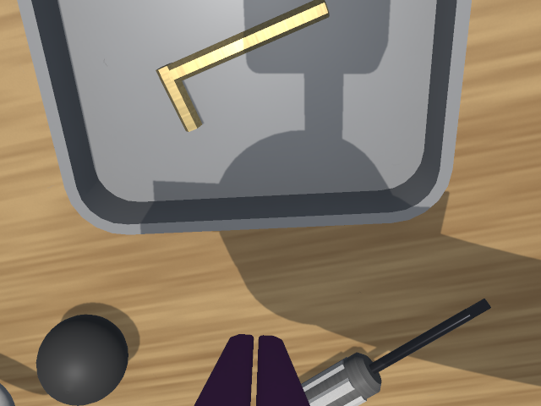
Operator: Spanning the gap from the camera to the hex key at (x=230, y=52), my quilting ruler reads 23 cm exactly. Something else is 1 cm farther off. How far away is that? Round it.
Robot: 24 cm
